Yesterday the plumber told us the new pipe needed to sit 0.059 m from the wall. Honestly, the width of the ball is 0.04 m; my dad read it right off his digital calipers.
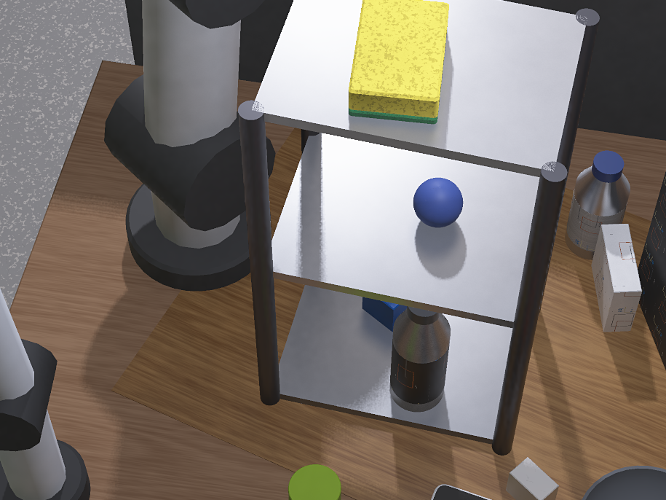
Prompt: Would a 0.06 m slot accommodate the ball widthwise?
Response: Yes.

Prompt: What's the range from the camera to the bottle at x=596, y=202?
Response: 1.42 m.

